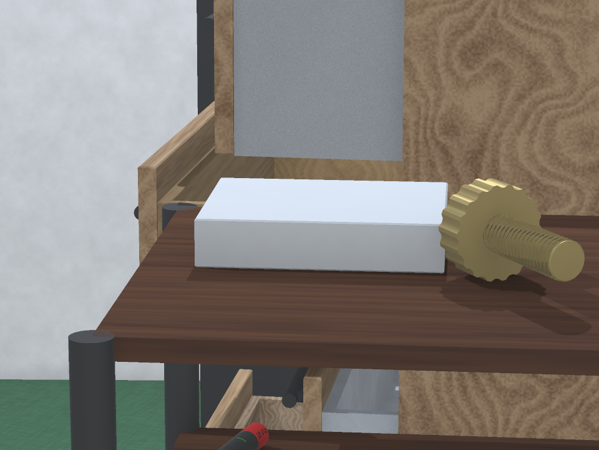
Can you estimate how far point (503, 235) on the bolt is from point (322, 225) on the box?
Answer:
3.7 inches
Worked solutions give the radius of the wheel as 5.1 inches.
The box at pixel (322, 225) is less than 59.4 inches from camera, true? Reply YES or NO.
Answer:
YES
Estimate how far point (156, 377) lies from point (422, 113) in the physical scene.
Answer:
132.1 inches
